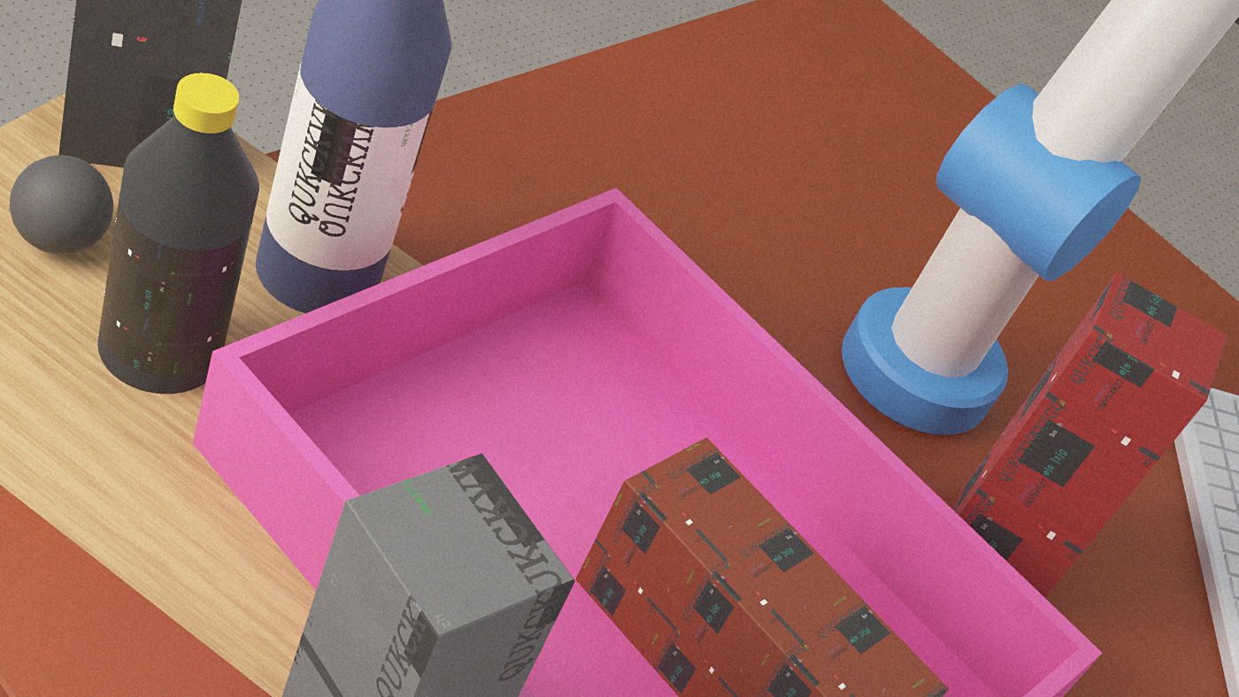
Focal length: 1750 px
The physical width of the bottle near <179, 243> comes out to 2.6 inches.
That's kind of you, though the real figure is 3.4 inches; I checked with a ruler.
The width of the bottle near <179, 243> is 3.4 inches.
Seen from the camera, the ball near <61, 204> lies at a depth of 49.5 inches.
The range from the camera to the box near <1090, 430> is 49.2 inches.
